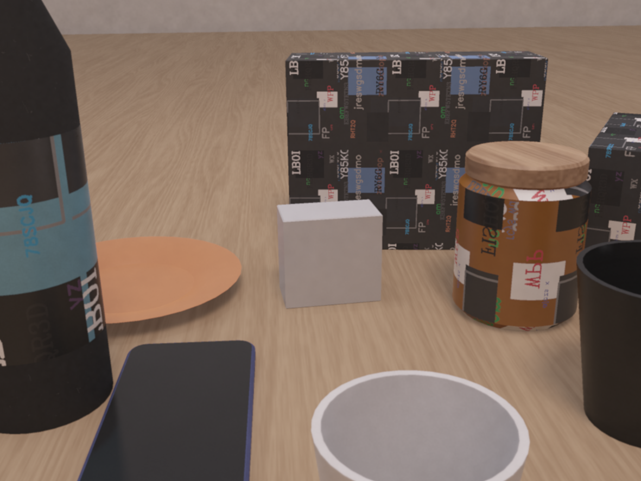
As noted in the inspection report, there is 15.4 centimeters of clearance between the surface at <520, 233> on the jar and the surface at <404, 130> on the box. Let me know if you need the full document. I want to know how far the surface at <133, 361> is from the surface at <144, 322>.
6.3 centimeters.
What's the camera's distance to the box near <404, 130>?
51.8 centimeters.
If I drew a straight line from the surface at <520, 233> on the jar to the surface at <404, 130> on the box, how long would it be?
15.4 centimeters.
